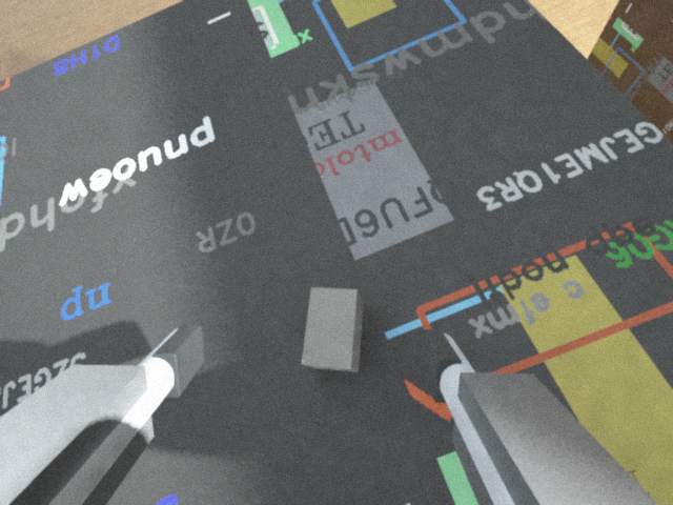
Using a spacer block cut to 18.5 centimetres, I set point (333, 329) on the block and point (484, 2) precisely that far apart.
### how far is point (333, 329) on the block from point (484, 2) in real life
18.5 centimetres

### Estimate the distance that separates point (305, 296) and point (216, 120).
11.1 centimetres

